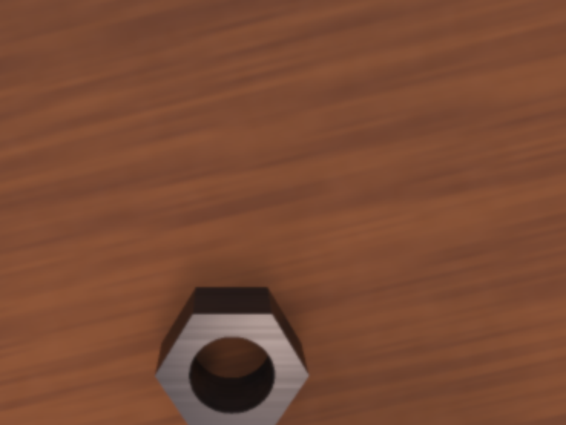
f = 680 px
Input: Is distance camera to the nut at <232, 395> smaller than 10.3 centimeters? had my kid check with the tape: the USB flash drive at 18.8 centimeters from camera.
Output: no
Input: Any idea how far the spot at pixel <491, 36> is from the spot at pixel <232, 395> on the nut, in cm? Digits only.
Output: 8.7
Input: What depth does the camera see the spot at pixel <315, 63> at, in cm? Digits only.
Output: 12.8
